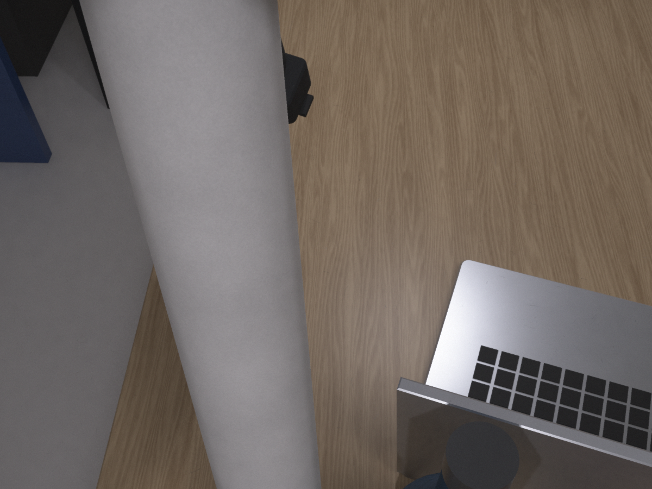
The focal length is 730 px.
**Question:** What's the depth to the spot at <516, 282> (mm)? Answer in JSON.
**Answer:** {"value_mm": 707}

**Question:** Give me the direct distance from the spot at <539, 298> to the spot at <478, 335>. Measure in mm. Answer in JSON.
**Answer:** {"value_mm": 75}

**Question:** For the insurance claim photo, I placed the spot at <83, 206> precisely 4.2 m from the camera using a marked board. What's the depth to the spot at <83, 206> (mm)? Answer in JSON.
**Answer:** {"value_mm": 4200}

